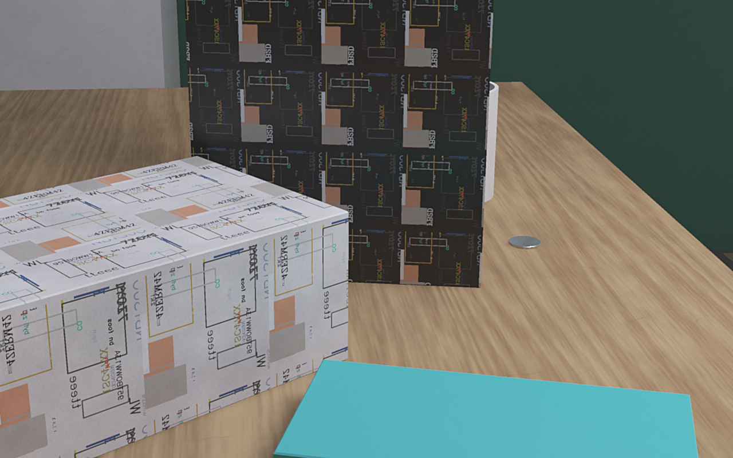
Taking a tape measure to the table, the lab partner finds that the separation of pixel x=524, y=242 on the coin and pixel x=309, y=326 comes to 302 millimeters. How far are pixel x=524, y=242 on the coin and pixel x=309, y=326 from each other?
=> No need to estimate: it's 302 millimeters.
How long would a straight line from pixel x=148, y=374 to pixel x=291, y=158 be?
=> 260 millimeters
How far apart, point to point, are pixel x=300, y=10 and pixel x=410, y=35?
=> I get 81 millimeters.
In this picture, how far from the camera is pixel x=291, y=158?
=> 876 millimeters from the camera.
